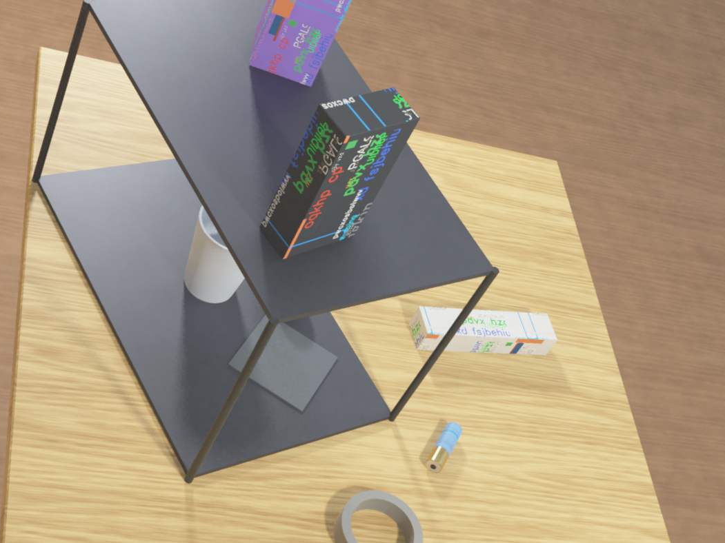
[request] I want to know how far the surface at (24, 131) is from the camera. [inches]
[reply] Around 107.1 inches
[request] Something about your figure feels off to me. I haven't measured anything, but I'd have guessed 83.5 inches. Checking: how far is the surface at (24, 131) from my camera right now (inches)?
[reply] Around 107.1 inches
